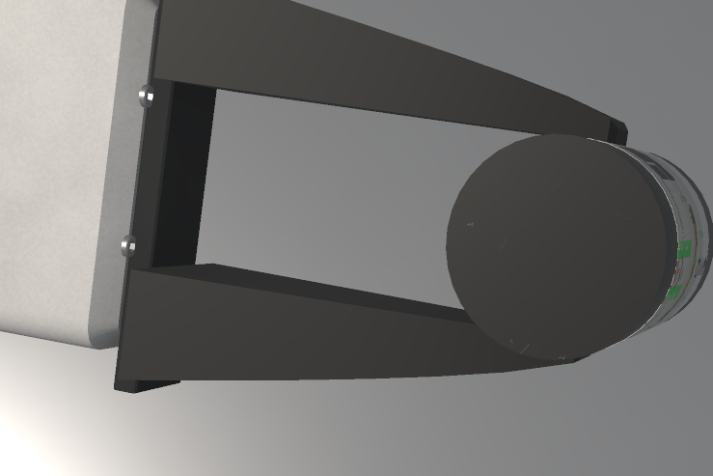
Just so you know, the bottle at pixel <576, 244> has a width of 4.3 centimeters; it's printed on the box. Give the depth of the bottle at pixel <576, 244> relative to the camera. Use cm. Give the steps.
Real span = 4.3 cm (from the question)
Opposite edges: (532, 136), (621, 340)
Span in pixels = sqrt((621 - 532)**2 + (340 - 136)**2) = 223 px
Focal length ~ 1600 px
Distance = focal length * real span / span in pixels = 1600 * 4.3 / 223 = 30.9 cm
